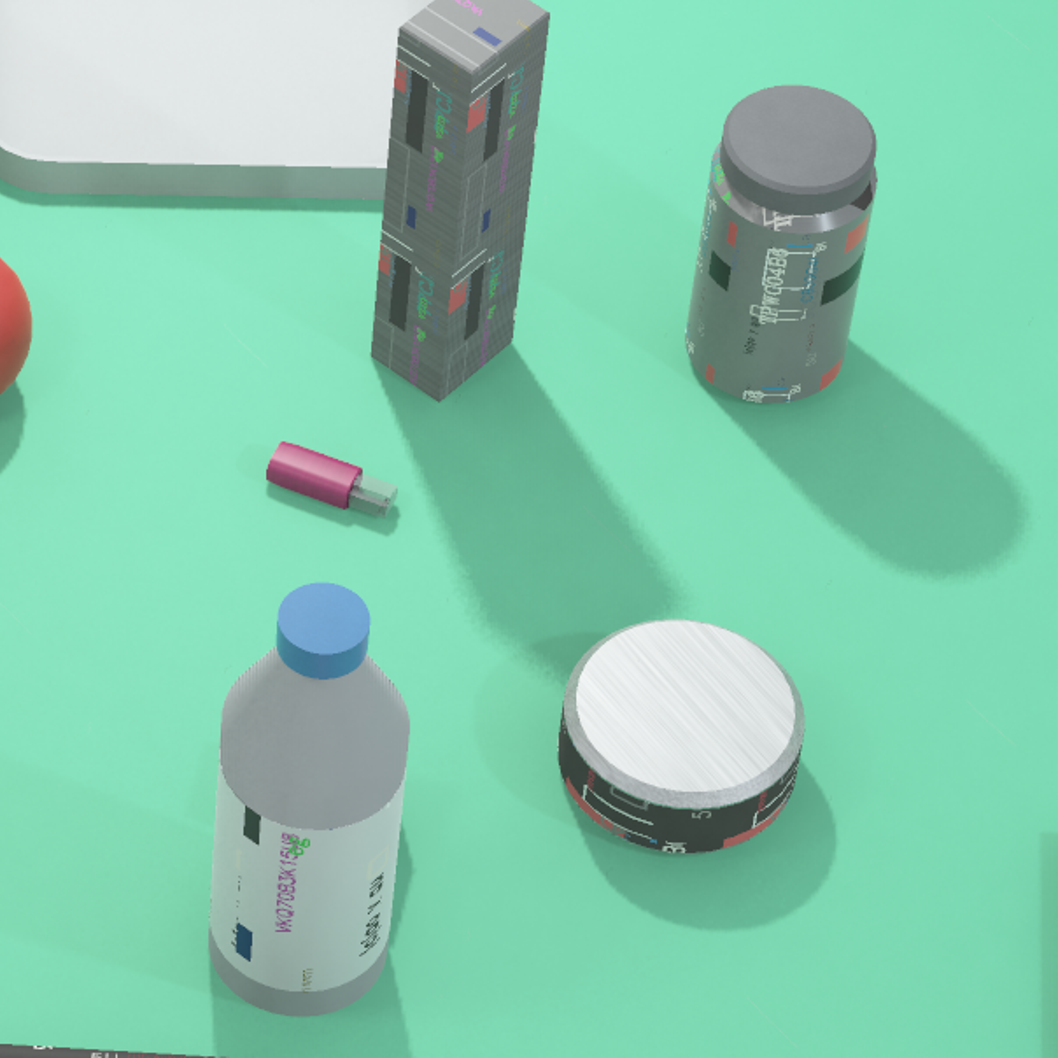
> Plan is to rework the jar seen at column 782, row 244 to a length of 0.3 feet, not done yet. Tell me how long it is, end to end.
I'd say 0.4 feet.
